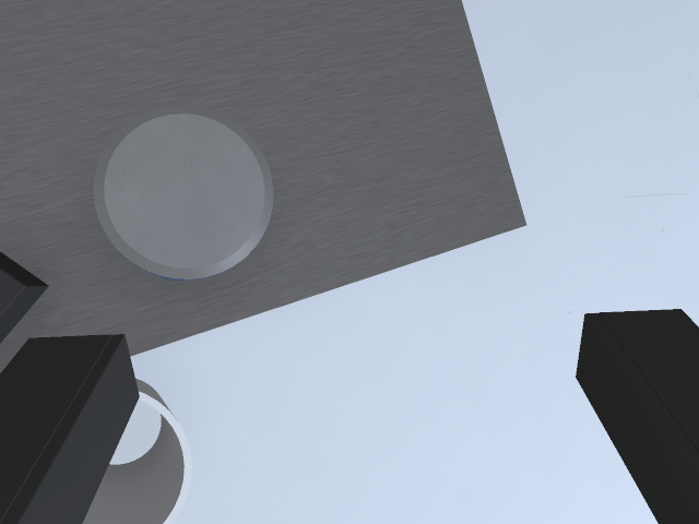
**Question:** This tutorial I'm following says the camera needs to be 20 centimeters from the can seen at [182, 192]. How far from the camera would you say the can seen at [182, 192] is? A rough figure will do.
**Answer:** 23 centimeters

